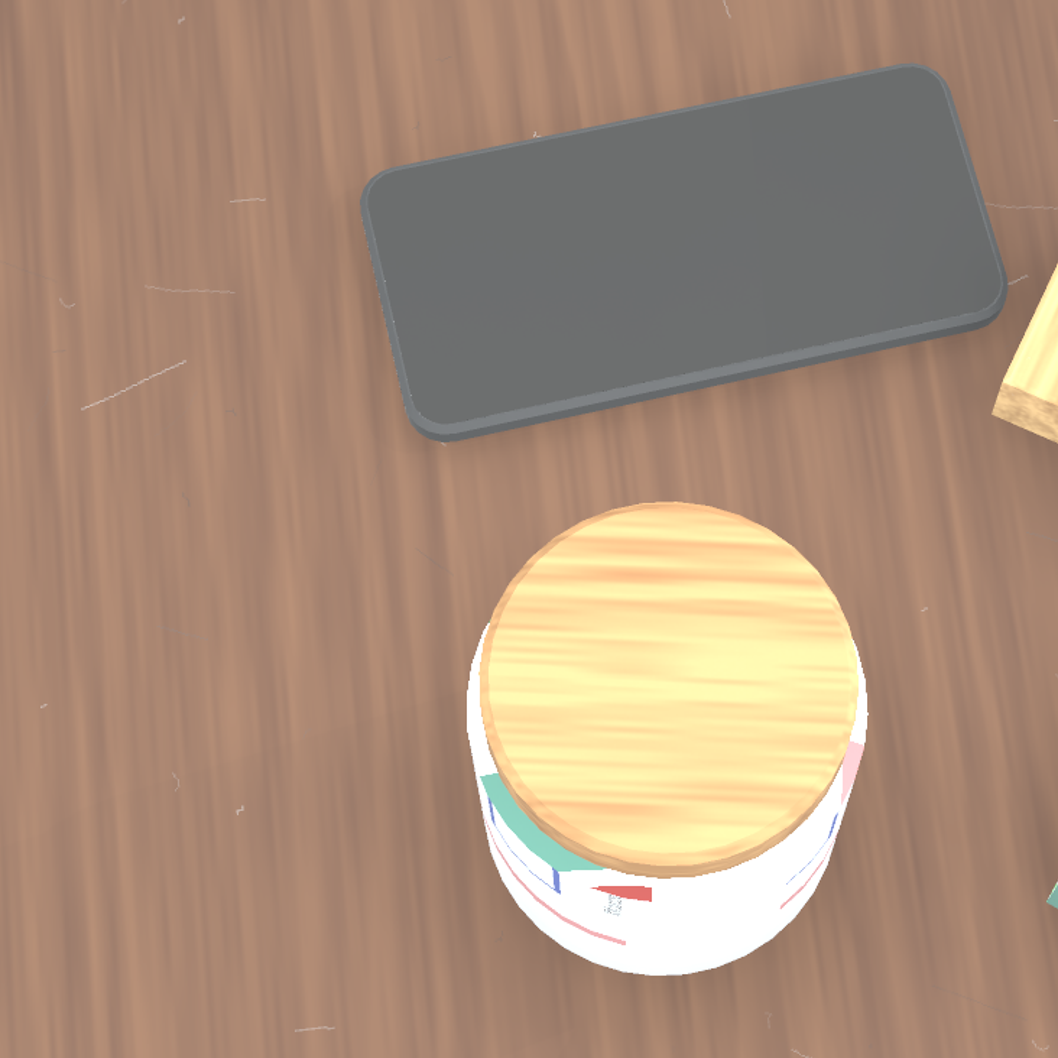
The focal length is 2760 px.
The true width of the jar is 0.08 meters.
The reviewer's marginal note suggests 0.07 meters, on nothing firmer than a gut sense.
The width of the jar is 0.08 meters.
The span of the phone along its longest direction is 0.15 meters.
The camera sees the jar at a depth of 0.53 meters.
